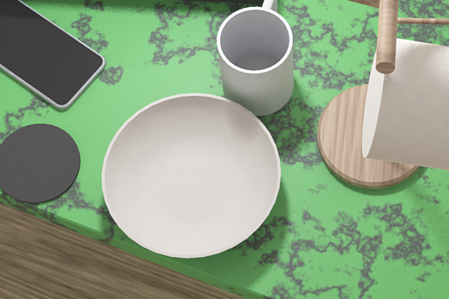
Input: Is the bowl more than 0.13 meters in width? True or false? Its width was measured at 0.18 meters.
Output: True
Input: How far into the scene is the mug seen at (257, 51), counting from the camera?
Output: 1.5 meters
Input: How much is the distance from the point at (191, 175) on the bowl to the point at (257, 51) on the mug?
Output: 0.16 meters
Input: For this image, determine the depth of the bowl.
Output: 1.44 meters
